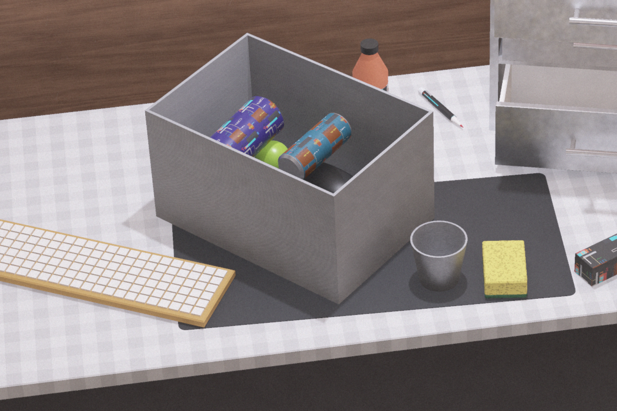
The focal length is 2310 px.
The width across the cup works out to 0.08 m.
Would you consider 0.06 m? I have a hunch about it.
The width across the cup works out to 0.08 m.
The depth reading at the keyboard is 3.7 m.
